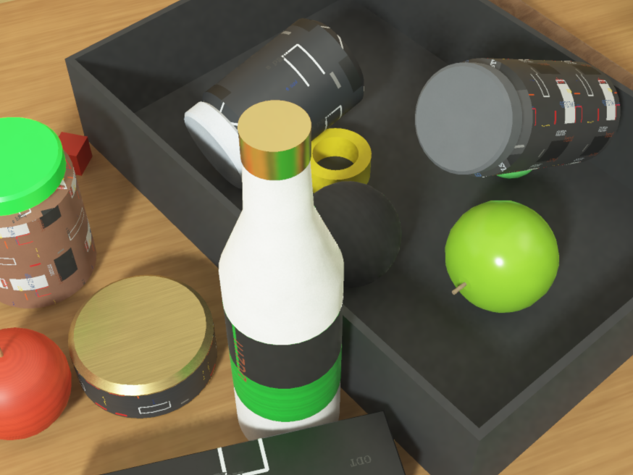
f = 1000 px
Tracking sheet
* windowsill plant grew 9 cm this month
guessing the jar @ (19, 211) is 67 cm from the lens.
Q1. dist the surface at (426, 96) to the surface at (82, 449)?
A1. about 28 cm

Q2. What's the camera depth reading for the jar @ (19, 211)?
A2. about 56 cm

